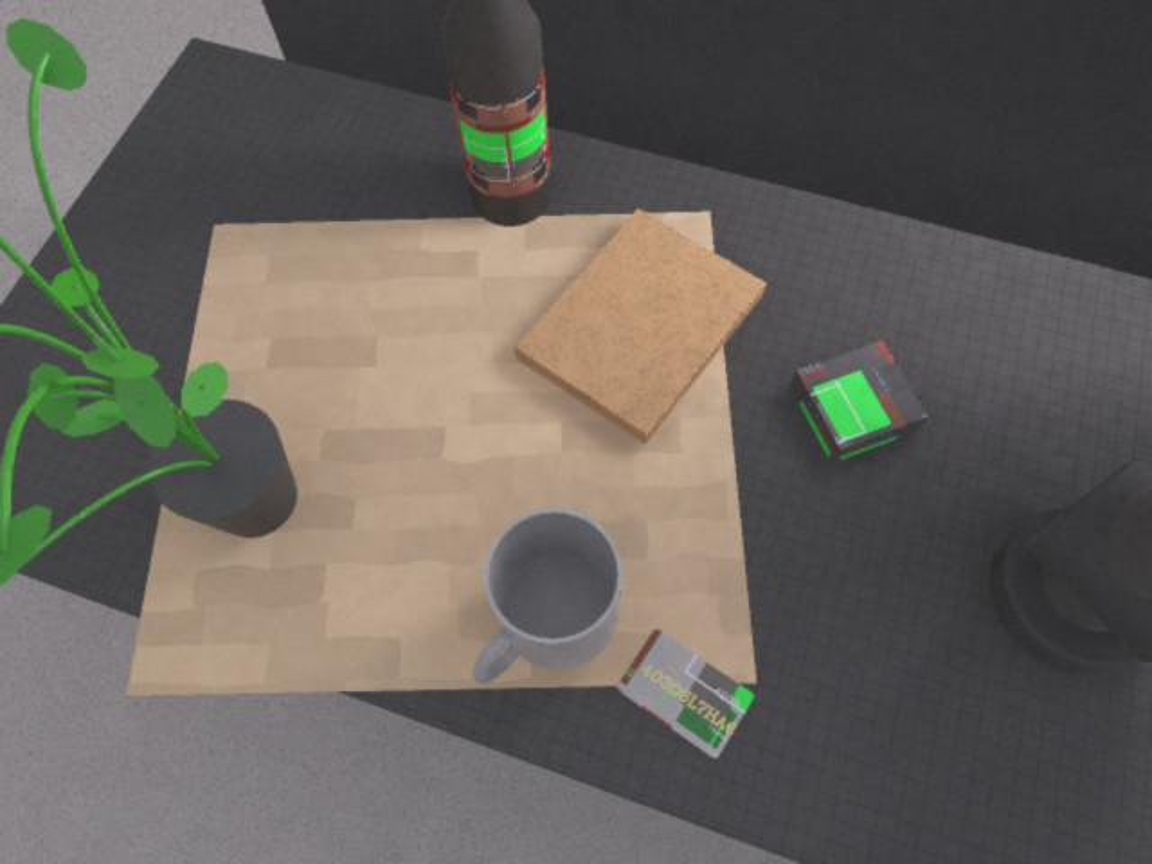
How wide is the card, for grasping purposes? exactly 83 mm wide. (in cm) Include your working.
Real size ≈ 8.3 cm (as stated)
So the width is 8.3 cm.
